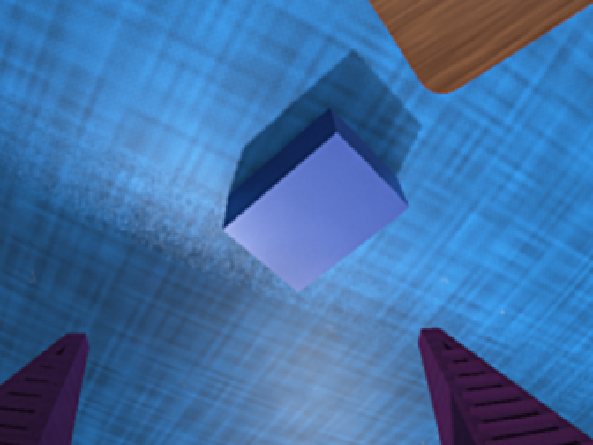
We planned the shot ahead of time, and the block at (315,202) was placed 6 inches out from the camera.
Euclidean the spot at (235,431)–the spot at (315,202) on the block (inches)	5
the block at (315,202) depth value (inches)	6
